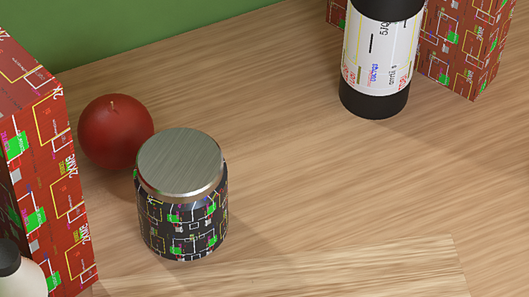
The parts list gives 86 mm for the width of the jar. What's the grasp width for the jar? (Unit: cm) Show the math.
Actual size = 8.6 cm (your figure)
There's nothing to calculate: the width is 8.6 cm.
